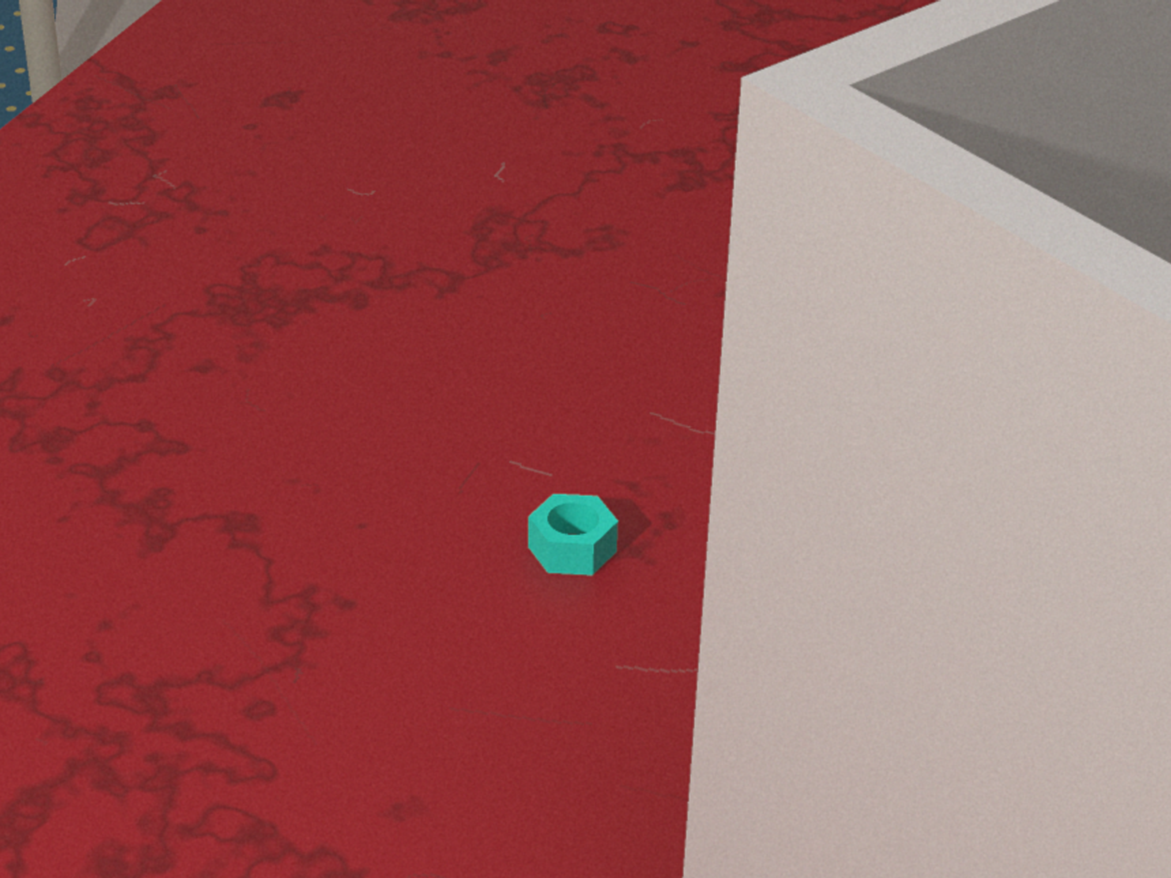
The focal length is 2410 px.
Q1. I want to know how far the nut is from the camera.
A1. 50.7 cm

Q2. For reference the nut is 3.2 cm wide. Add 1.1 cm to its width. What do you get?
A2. 4.3 cm

